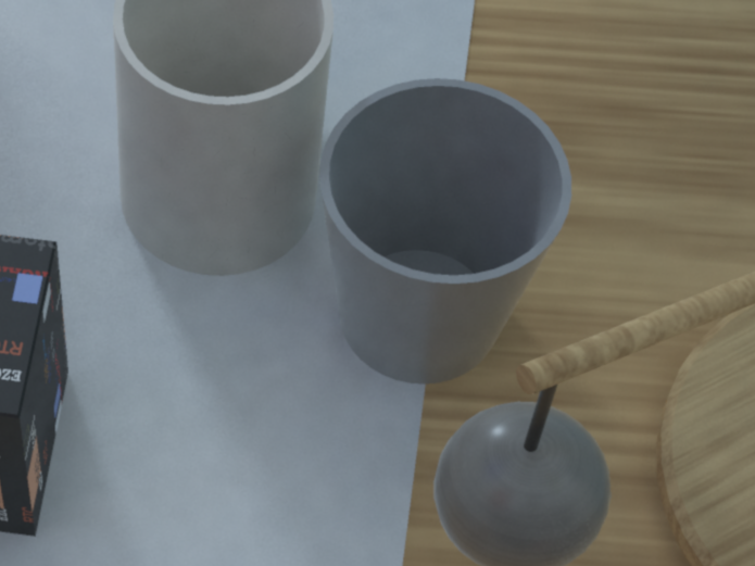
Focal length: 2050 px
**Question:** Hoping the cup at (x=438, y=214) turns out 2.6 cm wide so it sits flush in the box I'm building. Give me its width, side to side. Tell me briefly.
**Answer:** Around 7.5 cm across.

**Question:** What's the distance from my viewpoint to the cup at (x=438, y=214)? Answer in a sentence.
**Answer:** It's 70.6 cm away.

